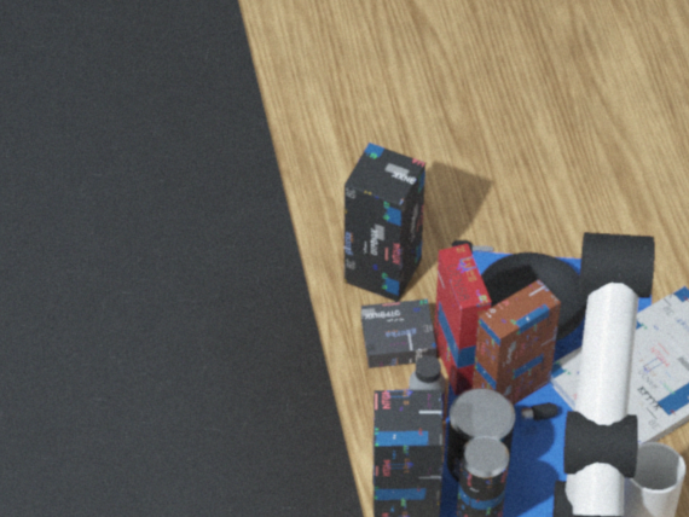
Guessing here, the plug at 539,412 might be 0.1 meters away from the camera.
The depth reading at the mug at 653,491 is 2.4 meters.
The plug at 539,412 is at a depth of 2.5 meters.
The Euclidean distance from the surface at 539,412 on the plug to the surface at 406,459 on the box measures 0.3 meters.
